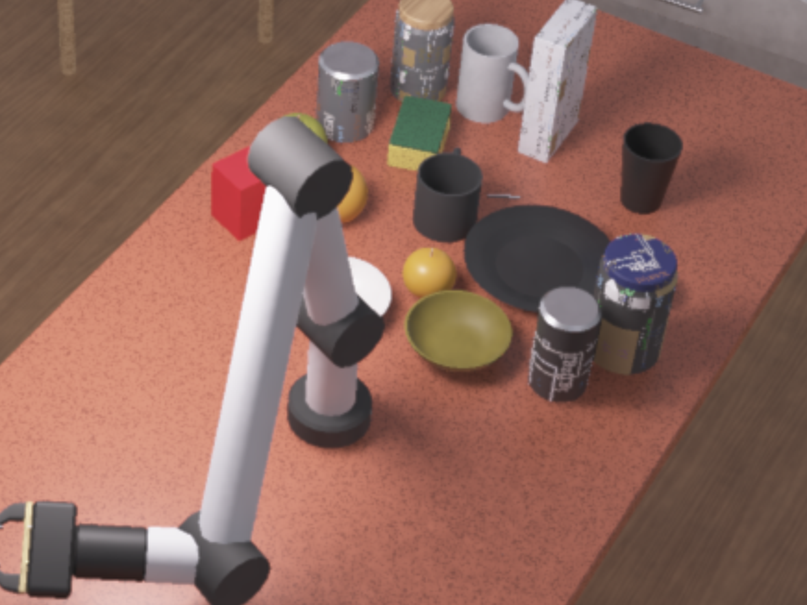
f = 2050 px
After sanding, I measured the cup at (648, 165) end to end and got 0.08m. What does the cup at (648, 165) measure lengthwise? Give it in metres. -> 0.08m
